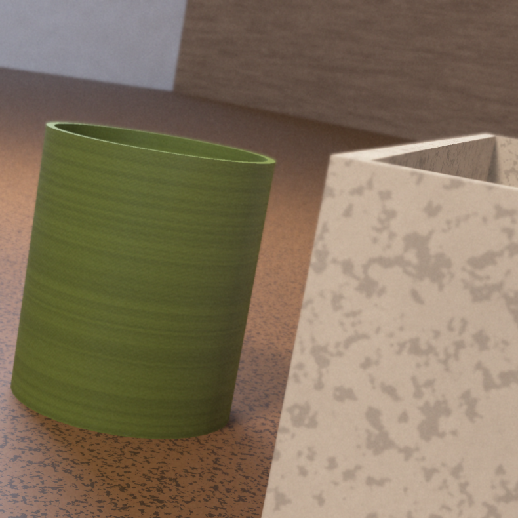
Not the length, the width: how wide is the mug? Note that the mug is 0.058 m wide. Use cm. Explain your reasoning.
Physical span = 5.8 cm (from the question)
Answer: 5.8 cm
